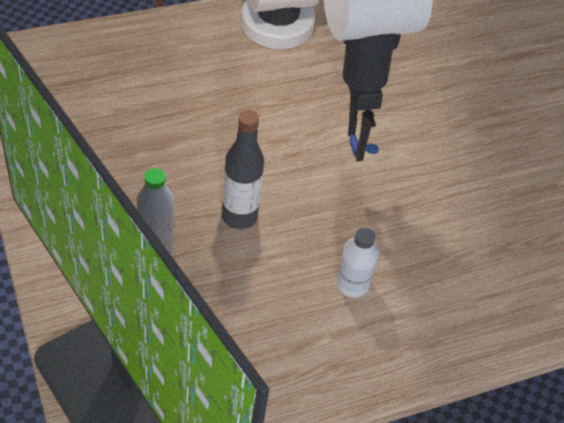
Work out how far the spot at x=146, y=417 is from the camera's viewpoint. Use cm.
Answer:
Roughly 133.6 cm from the viewpoint.
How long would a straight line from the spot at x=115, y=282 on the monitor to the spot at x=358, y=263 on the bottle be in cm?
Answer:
The distance is about 43.2 cm.
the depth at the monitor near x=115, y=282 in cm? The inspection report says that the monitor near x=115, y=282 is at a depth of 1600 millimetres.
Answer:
It's 160 cm.
